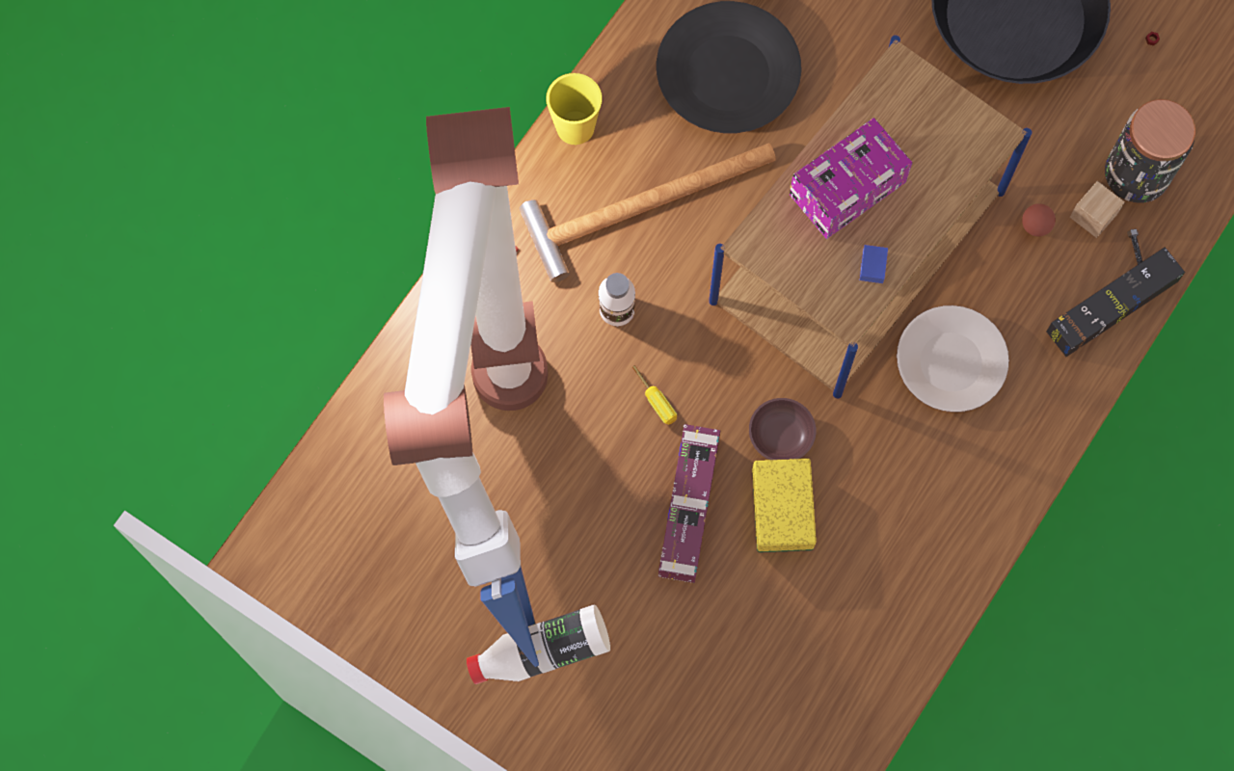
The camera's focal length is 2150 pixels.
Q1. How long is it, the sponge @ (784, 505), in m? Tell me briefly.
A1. 0.11m, roughly.

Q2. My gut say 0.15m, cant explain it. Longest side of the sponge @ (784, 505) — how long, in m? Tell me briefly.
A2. 0.11m end to end.

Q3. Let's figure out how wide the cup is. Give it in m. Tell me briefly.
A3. Approximately 0.07m.

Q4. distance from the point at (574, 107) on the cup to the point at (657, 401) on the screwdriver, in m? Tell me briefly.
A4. Roughly 0.43m.

